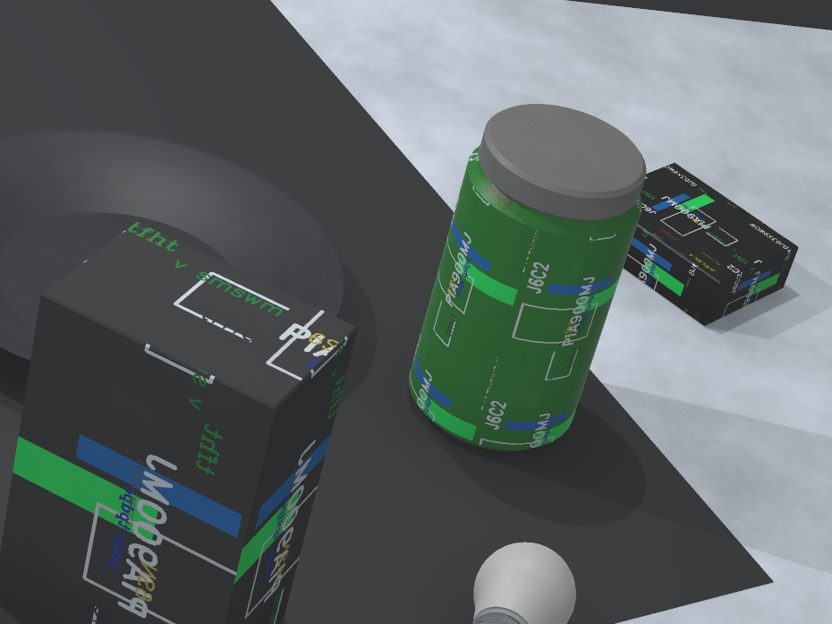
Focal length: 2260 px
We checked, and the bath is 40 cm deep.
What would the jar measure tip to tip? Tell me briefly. About 15.7 cm, I think.
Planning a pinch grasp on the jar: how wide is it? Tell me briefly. It's about 7.7 cm across.
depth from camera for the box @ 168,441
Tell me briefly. Depth: 80 cm.
